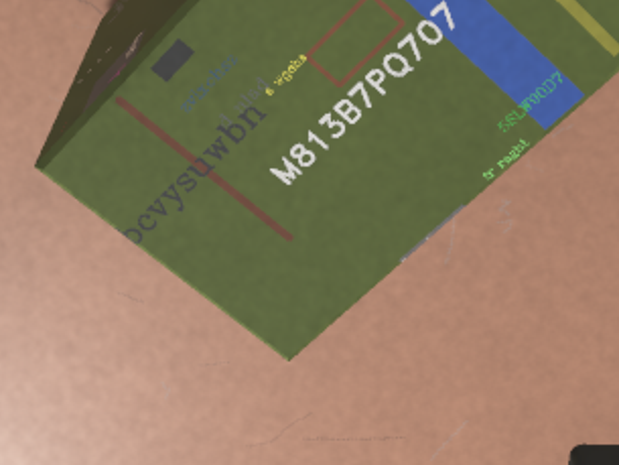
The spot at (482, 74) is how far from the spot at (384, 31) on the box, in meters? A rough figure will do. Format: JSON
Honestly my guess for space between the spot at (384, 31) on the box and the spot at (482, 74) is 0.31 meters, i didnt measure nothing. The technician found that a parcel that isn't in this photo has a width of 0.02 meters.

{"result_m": 0.01}

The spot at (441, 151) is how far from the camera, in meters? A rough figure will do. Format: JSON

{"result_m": 0.14}

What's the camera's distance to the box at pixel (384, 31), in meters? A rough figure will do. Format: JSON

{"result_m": 0.13}

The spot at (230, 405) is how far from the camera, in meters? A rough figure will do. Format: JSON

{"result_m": 0.21}

